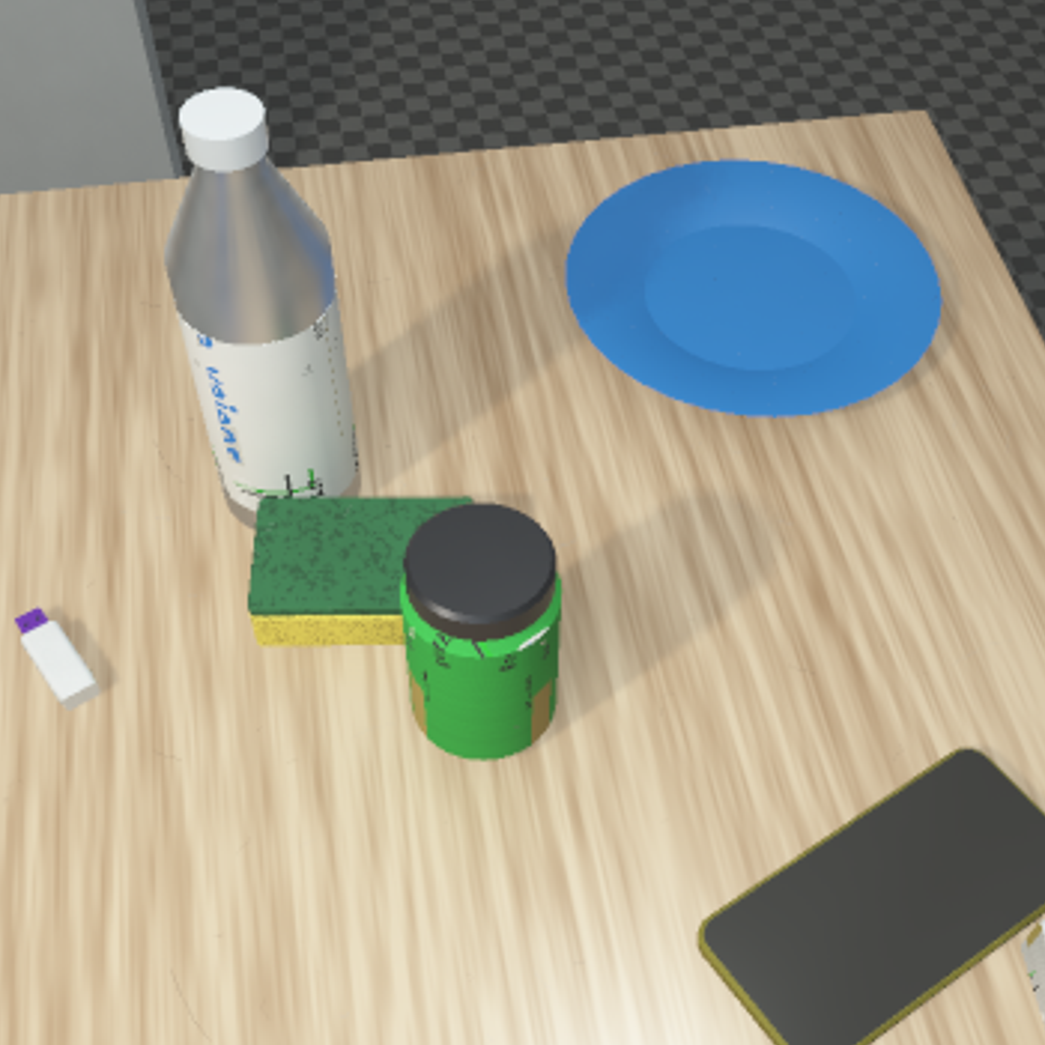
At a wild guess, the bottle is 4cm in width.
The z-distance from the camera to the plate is 75cm.
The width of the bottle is 6cm.
